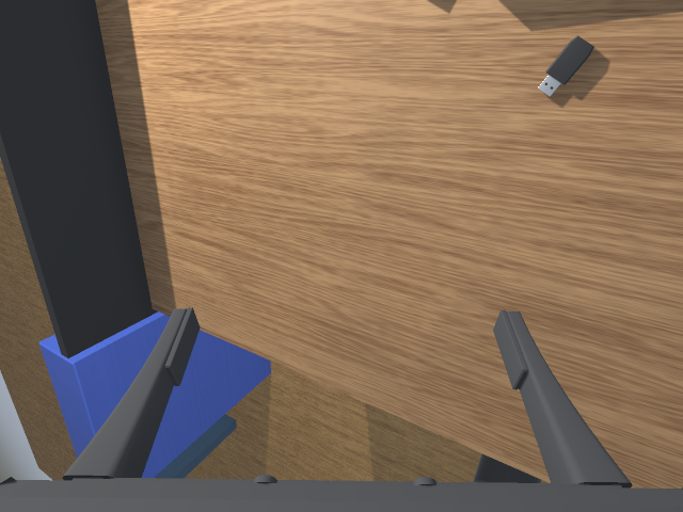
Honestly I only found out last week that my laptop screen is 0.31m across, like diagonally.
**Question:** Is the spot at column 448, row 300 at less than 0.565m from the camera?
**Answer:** yes

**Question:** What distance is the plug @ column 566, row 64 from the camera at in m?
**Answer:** about 0.311m

